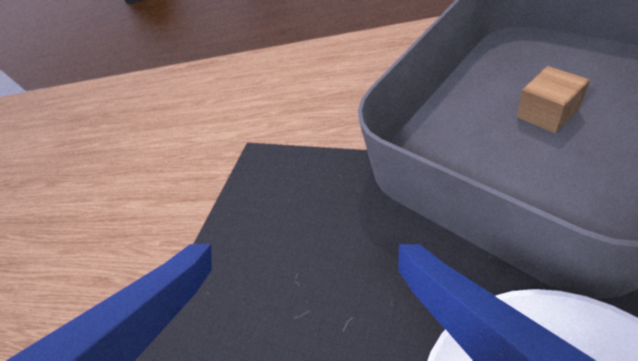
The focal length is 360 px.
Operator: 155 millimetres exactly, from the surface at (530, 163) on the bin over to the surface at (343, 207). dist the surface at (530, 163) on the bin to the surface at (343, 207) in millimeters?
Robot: 155 millimetres
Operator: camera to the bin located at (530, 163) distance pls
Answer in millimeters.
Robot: 288 millimetres
